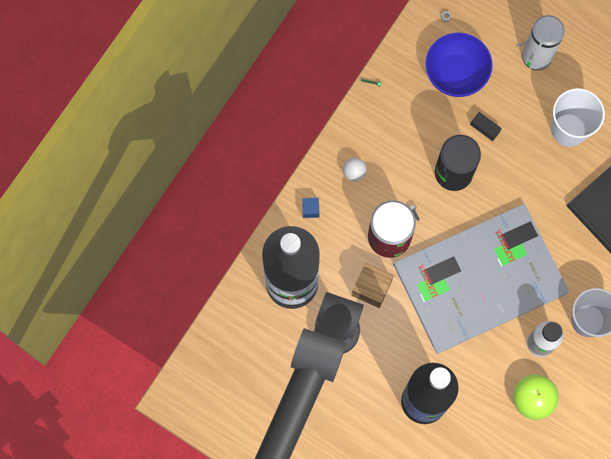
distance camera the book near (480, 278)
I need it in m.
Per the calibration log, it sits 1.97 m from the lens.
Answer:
1.97 m
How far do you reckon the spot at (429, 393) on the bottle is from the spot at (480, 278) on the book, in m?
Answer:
0.25 m
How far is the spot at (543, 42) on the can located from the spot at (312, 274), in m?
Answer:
0.44 m
